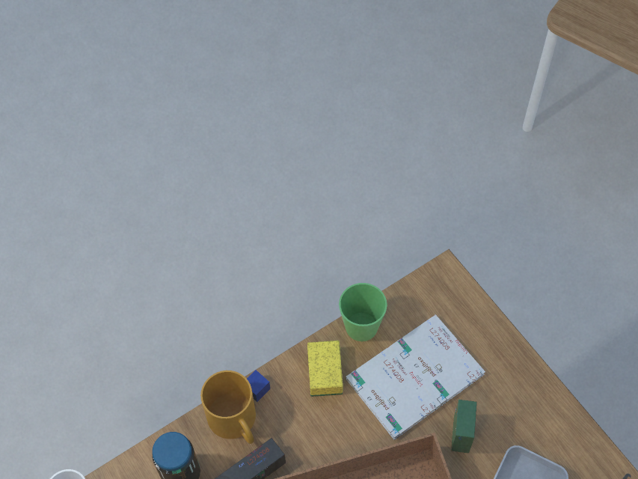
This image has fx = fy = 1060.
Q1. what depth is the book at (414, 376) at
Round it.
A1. 1.9 meters

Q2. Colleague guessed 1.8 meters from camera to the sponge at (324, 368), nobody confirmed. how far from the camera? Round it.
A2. 1.9 meters

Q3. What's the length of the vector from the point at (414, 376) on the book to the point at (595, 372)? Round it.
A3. 0.9 meters

